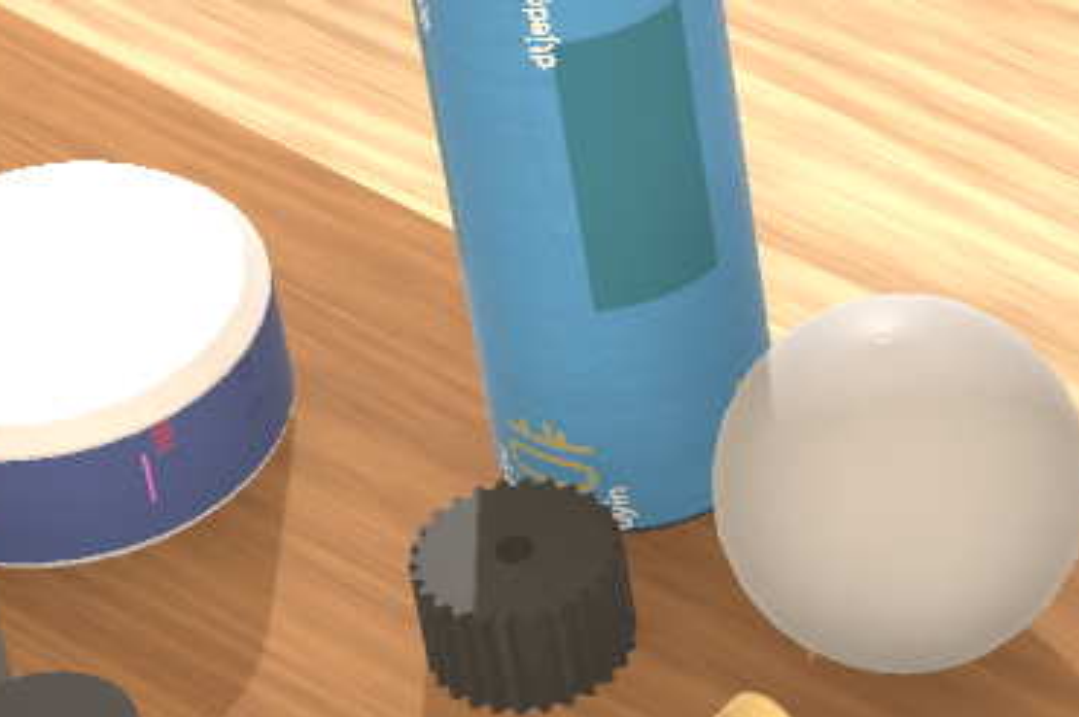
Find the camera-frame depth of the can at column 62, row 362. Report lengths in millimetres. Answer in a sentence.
Measured from the camera, the can at column 62, row 362 is 1011 millimetres away.
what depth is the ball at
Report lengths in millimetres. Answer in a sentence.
The distance between the lens and the ball is 925 millimetres.
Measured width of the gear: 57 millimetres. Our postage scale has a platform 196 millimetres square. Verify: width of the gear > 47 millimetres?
yes
